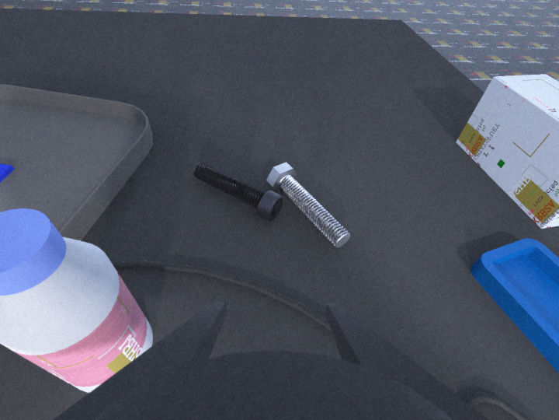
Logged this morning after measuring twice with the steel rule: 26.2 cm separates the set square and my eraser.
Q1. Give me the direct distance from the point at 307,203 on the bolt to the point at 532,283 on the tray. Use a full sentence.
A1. The Euclidean distance from the point at 307,203 on the bolt to the point at 532,283 on the tray measures 18.6 cm.

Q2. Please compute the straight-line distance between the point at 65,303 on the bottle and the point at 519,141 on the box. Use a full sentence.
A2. A string stretched from the point at 65,303 on the bottle to the point at 519,141 on the box would measure 37 cm.

